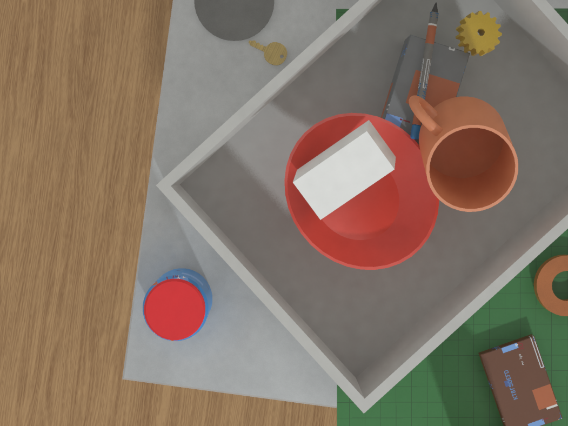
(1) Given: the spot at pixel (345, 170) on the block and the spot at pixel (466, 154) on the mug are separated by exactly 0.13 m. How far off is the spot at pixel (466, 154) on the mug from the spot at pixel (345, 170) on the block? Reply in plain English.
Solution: You said it's 0.13 m.
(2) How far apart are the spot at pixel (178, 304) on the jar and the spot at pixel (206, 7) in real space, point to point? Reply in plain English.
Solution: 0.29 m
